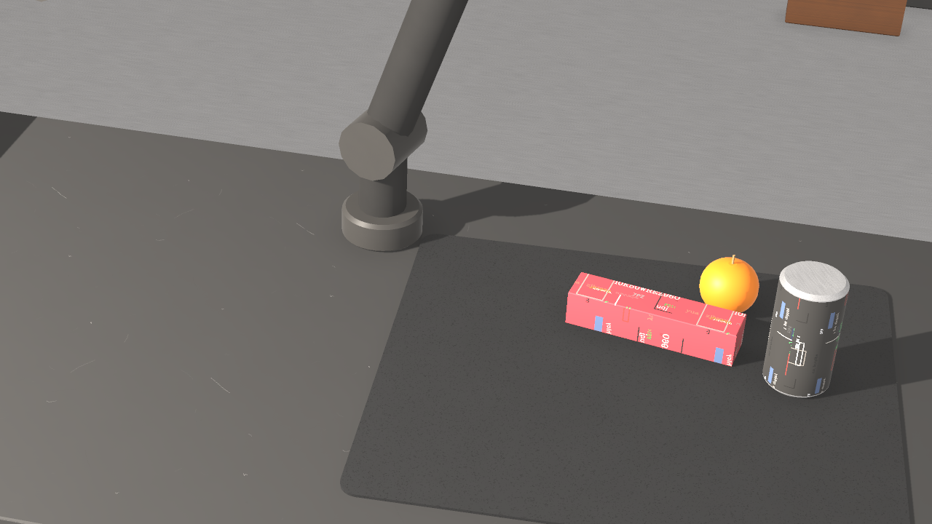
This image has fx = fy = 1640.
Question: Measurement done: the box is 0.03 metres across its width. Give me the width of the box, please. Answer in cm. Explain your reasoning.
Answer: Real size ≈ 3.0 cm (your figure)
So the width is 3.0 cm.
